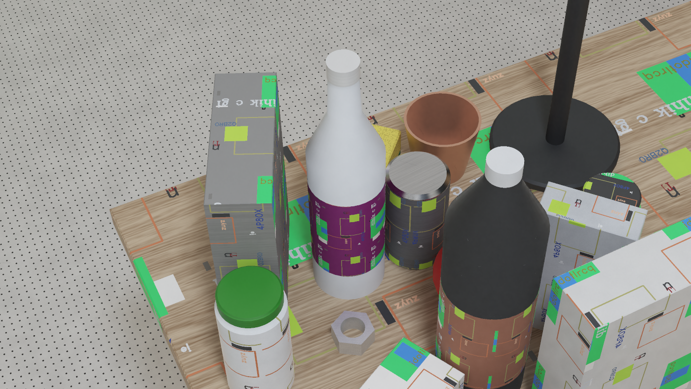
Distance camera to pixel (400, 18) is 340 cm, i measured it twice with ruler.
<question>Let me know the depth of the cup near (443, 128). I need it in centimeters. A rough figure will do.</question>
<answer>around 178 cm</answer>
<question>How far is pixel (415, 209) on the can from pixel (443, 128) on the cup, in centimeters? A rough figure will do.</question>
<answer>around 27 cm</answer>
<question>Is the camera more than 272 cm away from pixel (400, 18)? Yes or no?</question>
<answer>yes</answer>
